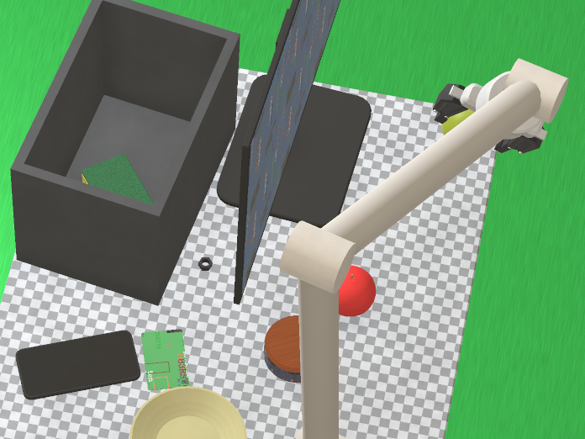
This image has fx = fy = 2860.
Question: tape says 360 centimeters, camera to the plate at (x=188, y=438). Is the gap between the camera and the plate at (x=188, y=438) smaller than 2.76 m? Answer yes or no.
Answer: no

